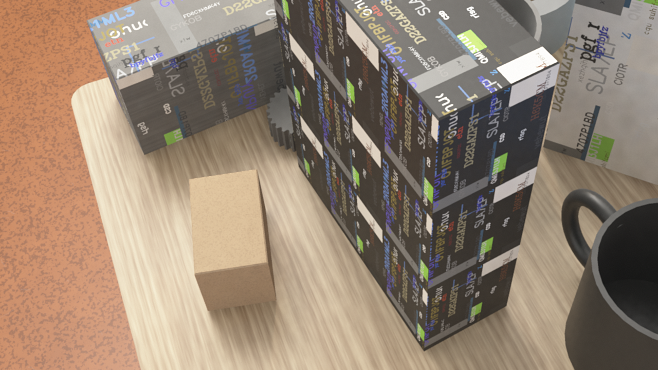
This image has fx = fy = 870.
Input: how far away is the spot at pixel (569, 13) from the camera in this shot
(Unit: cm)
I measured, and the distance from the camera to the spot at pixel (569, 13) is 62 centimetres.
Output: 62
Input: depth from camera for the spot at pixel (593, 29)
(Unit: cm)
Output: 49.2
